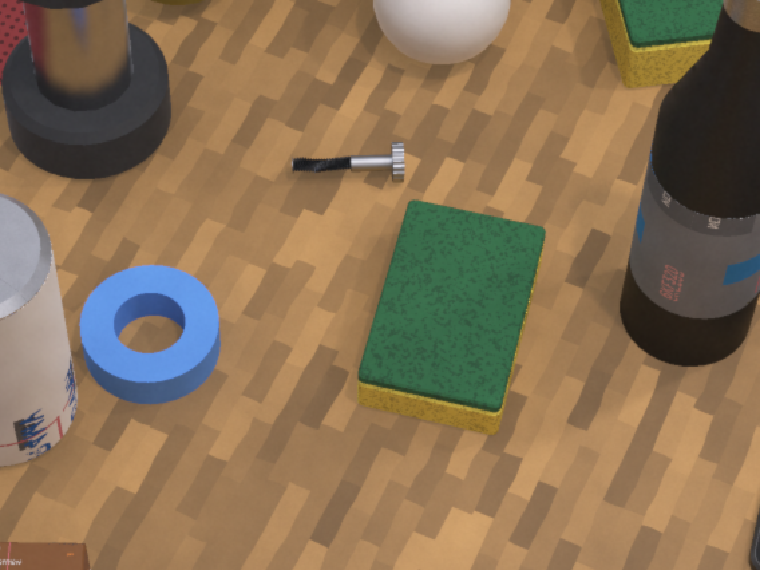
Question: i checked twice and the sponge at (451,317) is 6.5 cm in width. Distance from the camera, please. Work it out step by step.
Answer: Real size: about 6.5 cm (given)
Endpoints: (380, 298), (522, 333)
Apparent size = sqrt((522 - 380)^2 + (333 - 298)^2) = 146 px
Focal length: about 2250 px
Distance from the camera = focal length * real size / apparent size = 2250 * 6.5 / 146 = 100.2 cm
